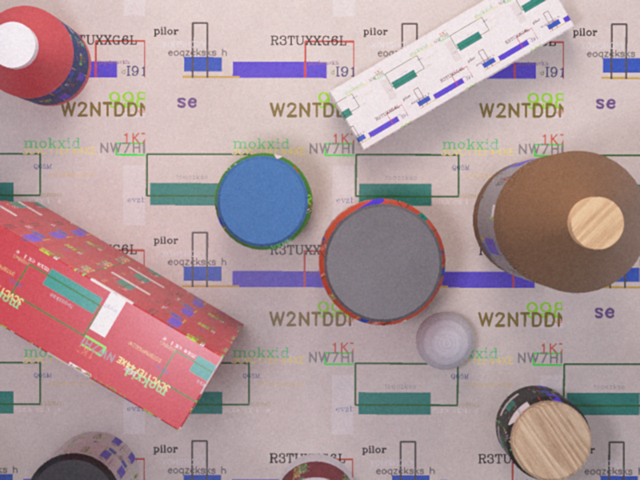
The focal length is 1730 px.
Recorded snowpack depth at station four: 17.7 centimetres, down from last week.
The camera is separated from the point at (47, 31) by 117.4 centimetres.
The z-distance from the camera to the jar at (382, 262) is 118.6 centimetres.
